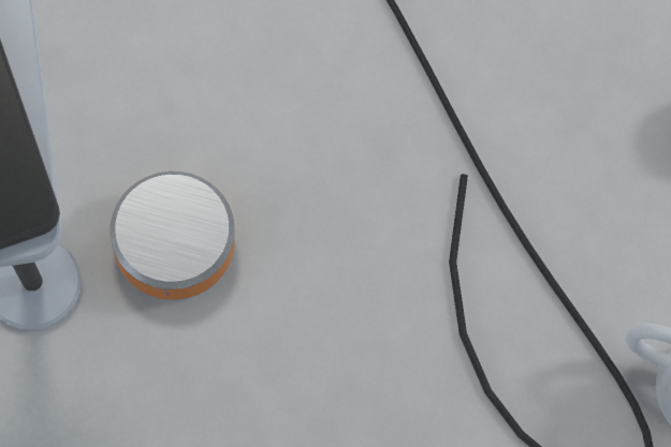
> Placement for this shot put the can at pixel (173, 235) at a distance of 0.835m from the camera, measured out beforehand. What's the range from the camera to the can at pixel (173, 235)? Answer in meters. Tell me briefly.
The can at pixel (173, 235) is at a depth of 0.835m.
